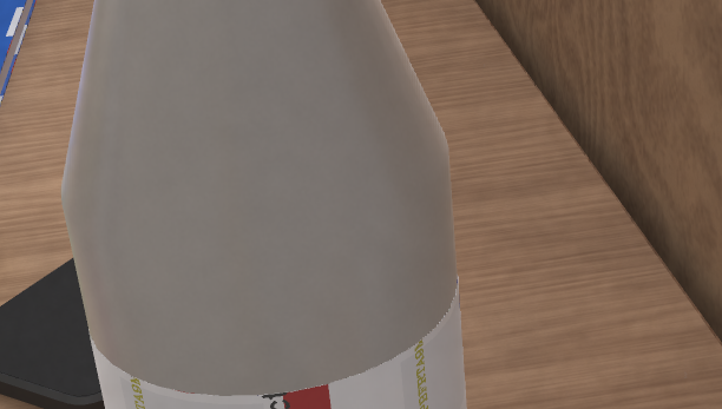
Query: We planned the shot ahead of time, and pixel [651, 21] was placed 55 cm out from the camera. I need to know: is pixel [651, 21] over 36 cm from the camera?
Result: Yes.
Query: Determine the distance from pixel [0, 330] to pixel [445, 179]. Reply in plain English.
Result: 32 cm
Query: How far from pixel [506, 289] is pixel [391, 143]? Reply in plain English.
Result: 31 cm
